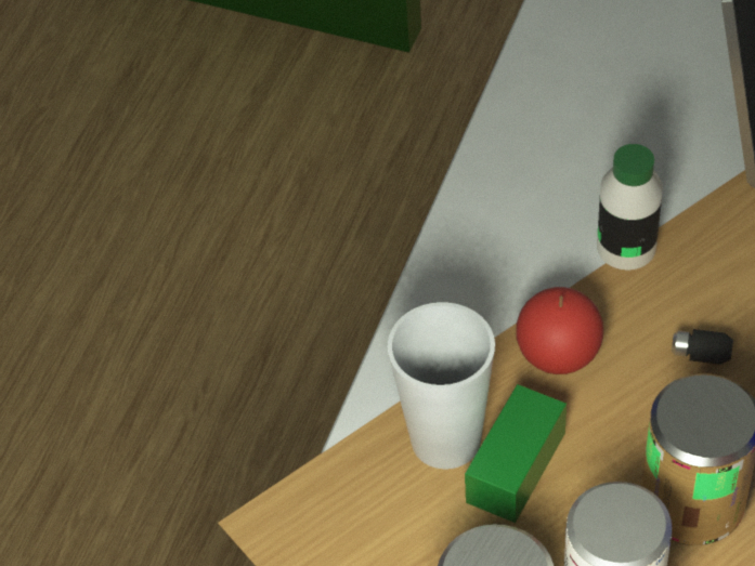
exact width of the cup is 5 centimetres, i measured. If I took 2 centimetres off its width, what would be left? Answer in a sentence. Going by the figure you gave, it's 3 centimetres.
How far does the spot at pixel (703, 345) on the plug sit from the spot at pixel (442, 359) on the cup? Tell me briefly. Straight line: 16 centimetres.
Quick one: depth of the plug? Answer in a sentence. It's 105 centimetres away.
